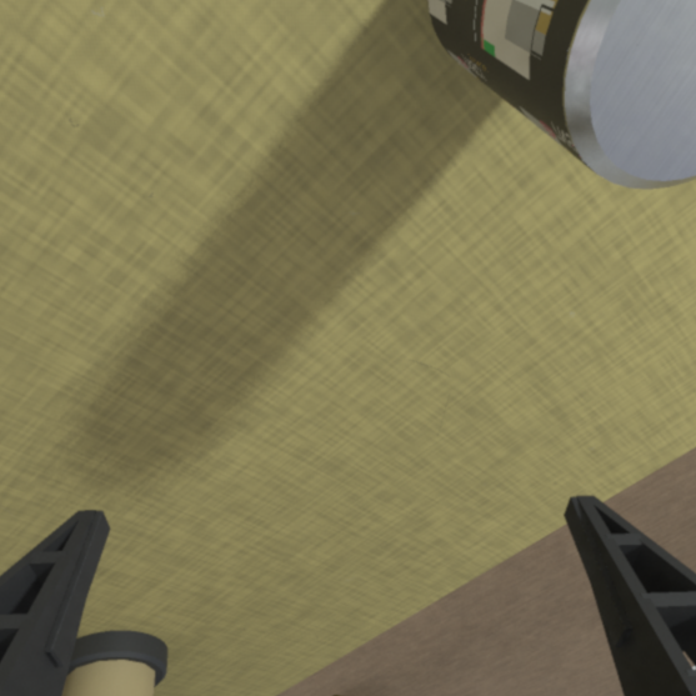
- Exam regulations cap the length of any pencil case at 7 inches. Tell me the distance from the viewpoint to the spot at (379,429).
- 14.7 inches.
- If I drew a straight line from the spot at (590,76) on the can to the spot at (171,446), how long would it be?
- Estimated: 11.8 inches.
